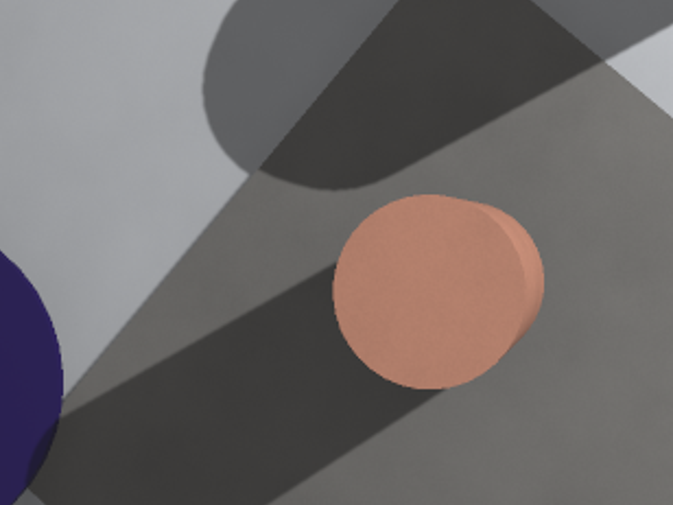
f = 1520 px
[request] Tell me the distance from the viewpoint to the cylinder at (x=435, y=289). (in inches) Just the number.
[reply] 14.4
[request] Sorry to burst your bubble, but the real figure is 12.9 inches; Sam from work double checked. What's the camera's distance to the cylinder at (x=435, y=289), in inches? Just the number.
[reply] 12.9
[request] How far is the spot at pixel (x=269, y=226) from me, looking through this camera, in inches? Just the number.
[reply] 16
